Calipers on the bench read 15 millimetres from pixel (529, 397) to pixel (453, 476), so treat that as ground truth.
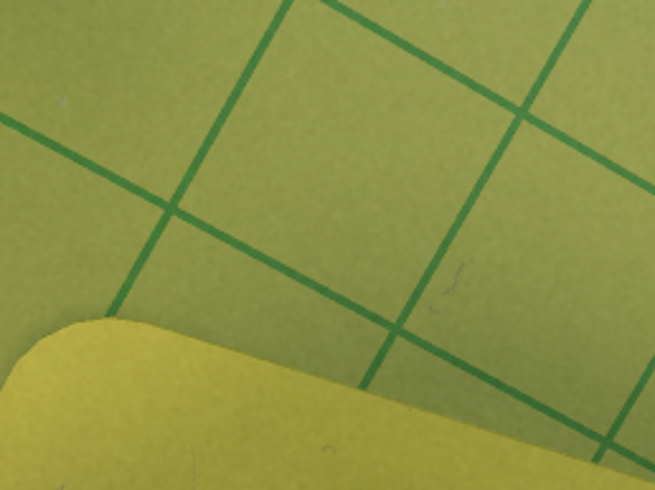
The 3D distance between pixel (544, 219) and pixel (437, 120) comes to 20 millimetres.
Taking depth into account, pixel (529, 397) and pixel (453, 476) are 15 millimetres apart.
